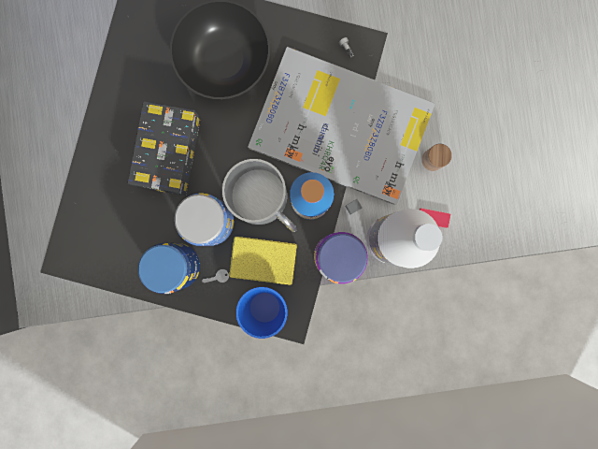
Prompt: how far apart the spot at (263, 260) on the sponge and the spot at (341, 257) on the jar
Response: 16.1 centimetres

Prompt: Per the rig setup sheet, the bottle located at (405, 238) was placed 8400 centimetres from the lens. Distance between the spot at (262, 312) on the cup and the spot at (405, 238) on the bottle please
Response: 31.8 centimetres

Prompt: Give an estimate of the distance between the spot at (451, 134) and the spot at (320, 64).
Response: 23.5 centimetres

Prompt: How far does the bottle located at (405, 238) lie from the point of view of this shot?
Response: That 8400 centimetres doesn't fit this picture. I'd estimate 77.1 centimetres.

